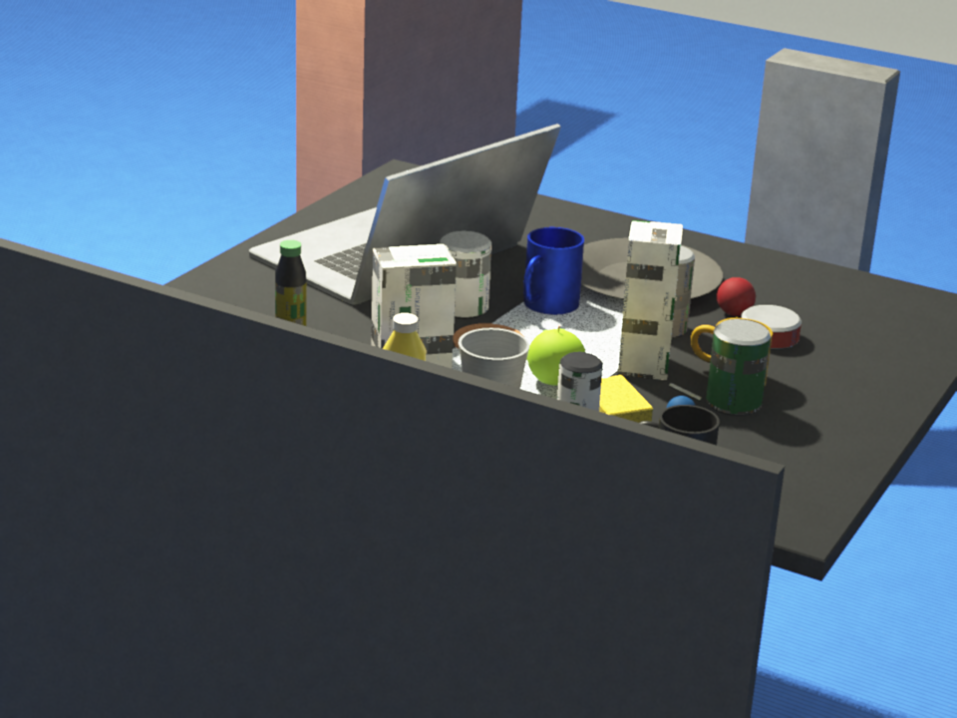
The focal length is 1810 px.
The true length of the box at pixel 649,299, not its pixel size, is 0.21 m.
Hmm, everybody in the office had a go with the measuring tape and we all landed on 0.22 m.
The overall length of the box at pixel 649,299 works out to 0.22 m.
